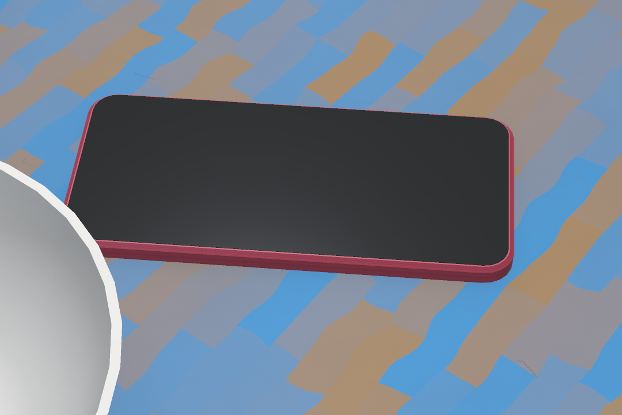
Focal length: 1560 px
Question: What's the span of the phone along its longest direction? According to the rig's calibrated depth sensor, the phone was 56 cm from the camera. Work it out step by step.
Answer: Depth = 56.0 cm (from the question)
Endpoints: (72, 172), (513, 202)
Size in the image = √((513 - 72)² + (202 - 172)²) = 442 px
True size = depth × size in the image / focal length = 56.0 × 442 / 1560 = 15.9 cm
